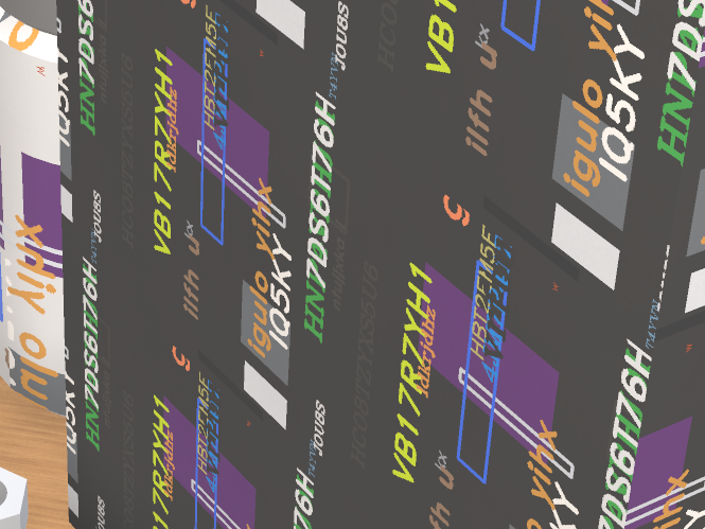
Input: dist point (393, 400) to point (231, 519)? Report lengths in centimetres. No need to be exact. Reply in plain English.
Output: Just about 10 cm.
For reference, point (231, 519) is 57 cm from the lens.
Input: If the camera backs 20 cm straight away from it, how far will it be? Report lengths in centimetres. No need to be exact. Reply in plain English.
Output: It works out to 77 cm.
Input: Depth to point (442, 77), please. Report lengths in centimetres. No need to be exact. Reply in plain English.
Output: Depth: 44 cm.
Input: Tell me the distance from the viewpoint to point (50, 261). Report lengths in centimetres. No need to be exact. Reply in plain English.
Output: Depth: 66 cm.
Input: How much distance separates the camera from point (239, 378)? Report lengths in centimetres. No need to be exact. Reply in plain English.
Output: It's 54 cm away.
